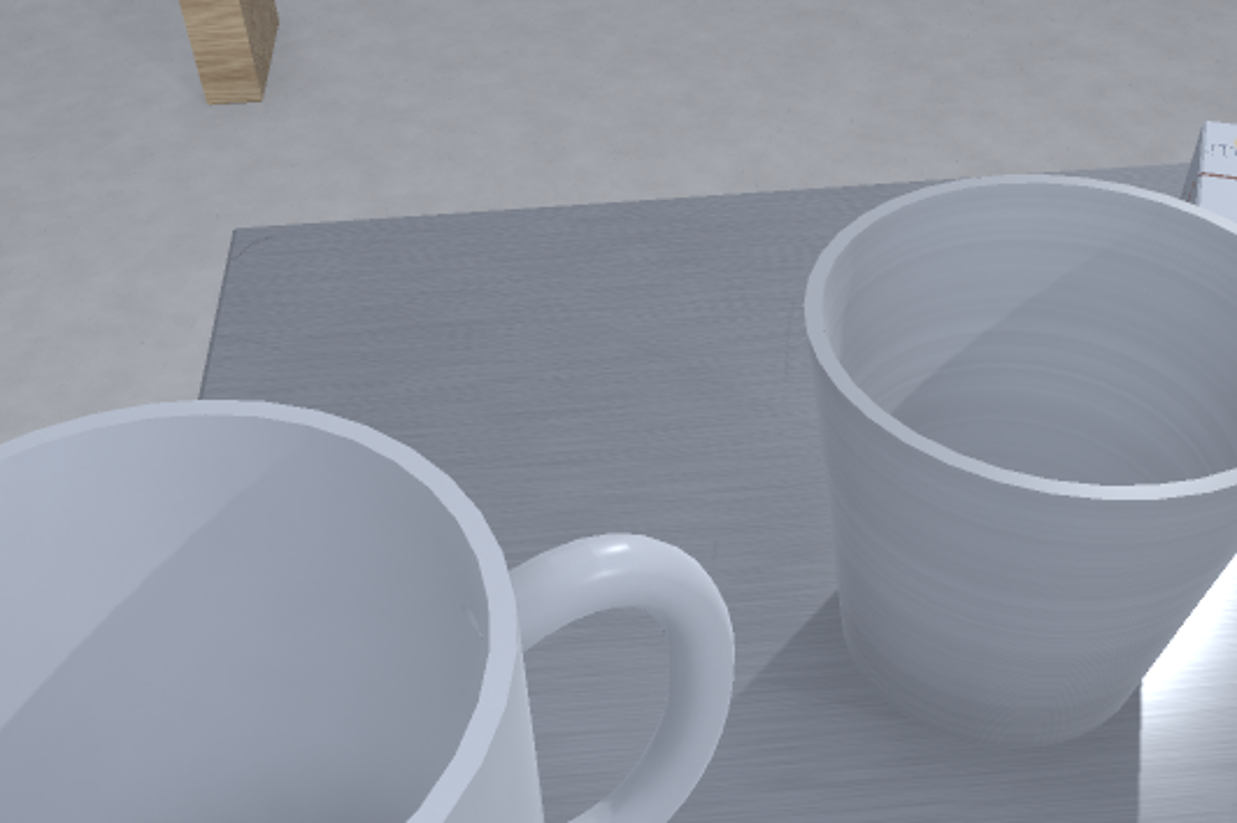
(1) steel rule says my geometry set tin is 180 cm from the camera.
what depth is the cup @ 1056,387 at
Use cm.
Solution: 28.2
